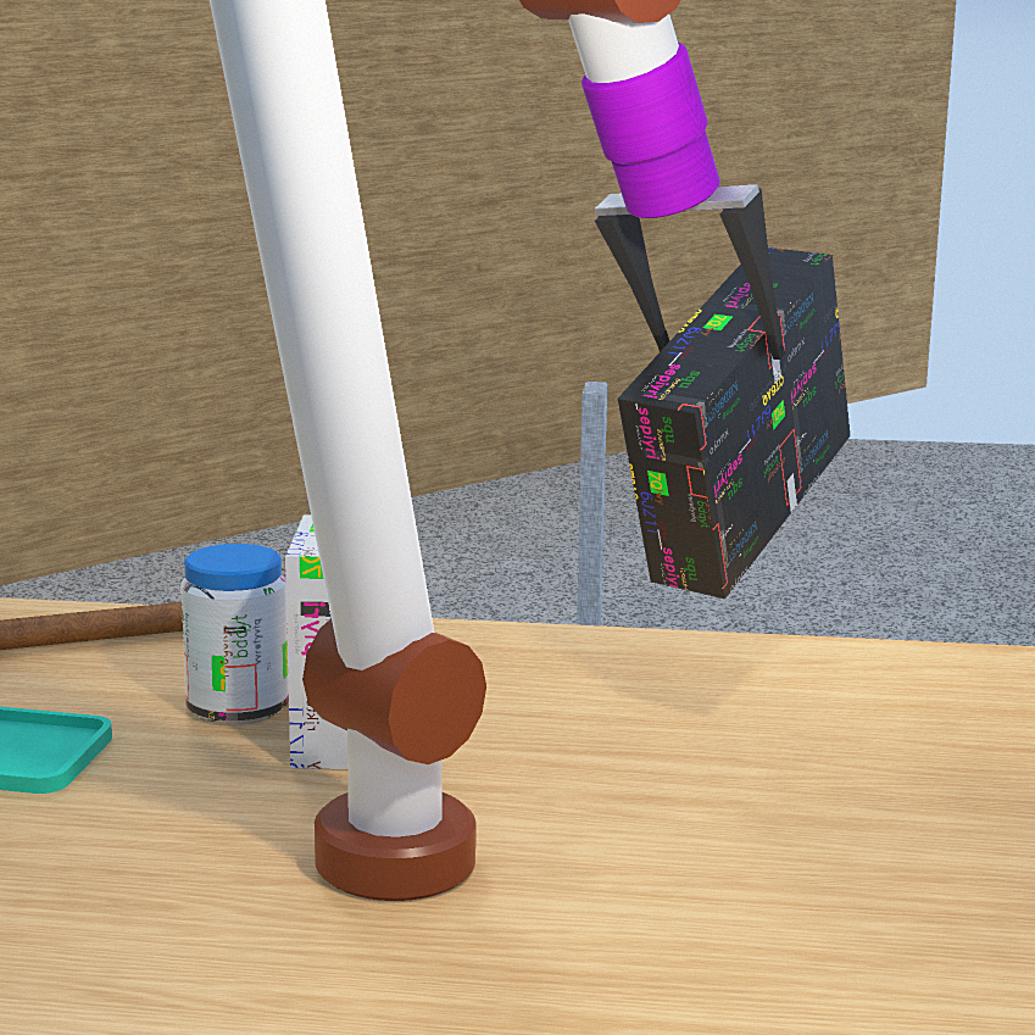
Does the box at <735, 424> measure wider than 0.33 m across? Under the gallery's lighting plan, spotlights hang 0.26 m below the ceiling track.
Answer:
No
